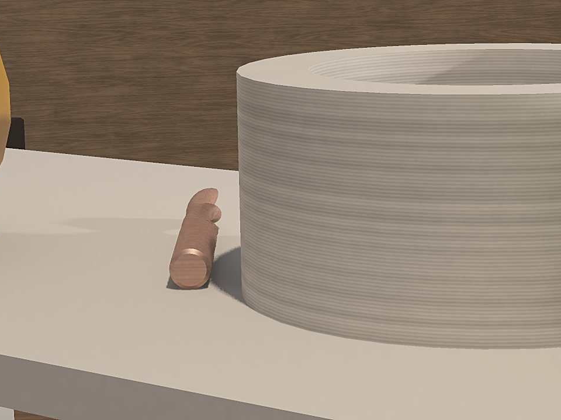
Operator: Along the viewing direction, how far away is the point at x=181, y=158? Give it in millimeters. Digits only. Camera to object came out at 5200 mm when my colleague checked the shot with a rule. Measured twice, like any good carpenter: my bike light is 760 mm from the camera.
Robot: 5200
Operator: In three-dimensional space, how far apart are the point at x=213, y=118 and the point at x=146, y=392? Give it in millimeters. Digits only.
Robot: 4784
